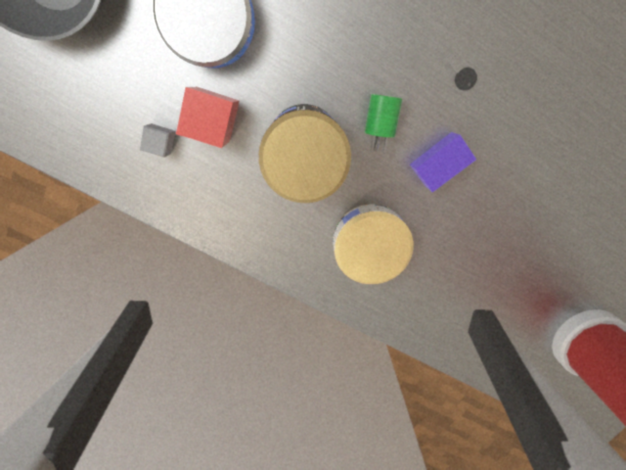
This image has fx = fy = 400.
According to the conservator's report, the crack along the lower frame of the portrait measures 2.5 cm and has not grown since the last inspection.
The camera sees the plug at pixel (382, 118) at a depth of 38.4 cm.
